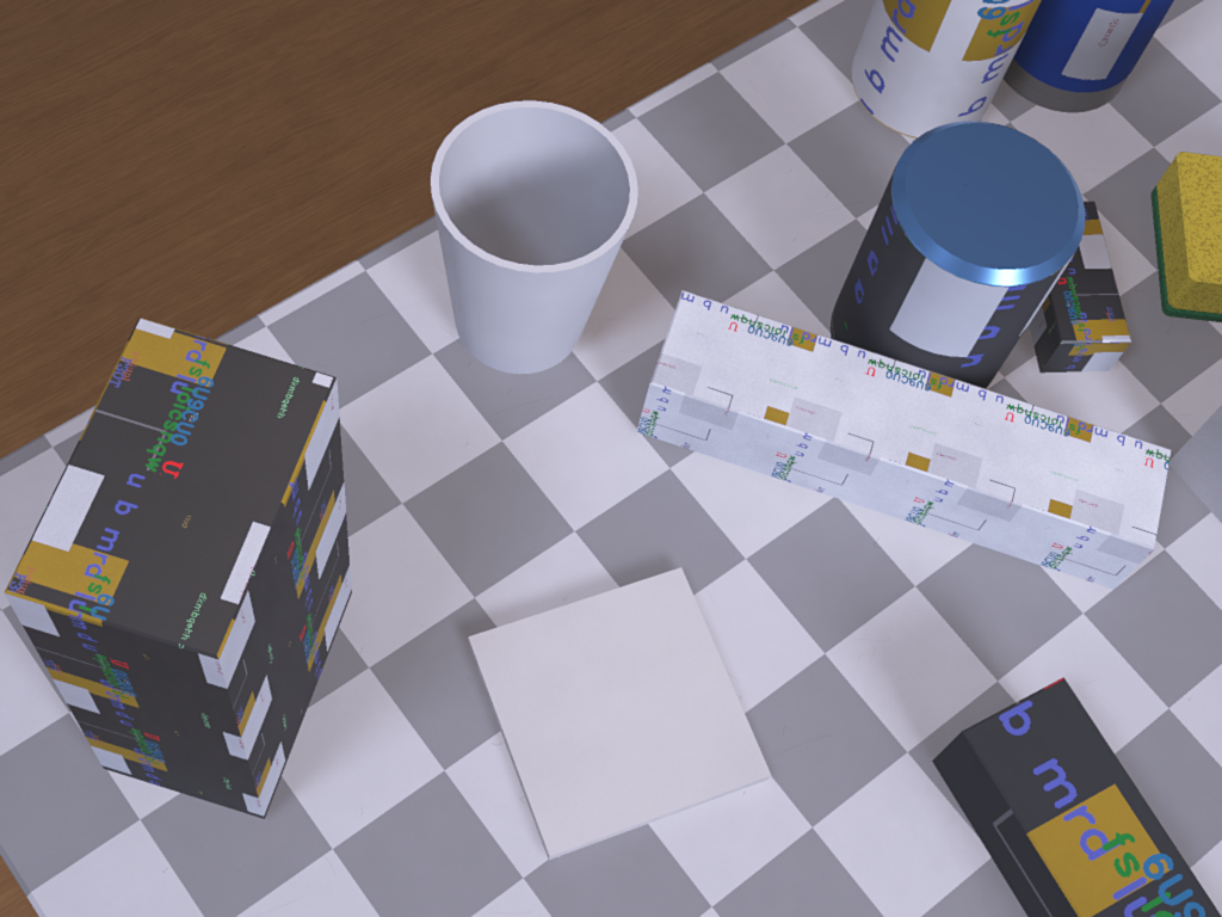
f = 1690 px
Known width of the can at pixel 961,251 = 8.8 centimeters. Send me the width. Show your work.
Real span ≈ 8.8 cm, as given
No estimate is needed, so the answer is 8.8 cm.
